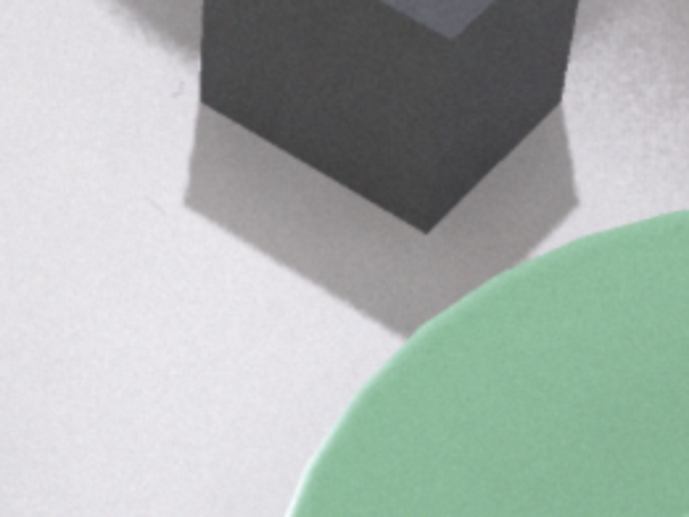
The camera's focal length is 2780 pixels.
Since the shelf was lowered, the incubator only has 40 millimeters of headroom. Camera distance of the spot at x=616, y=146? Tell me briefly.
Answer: 390 millimeters from the camera.
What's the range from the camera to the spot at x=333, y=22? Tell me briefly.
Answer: Somewhere near 361 millimeters.
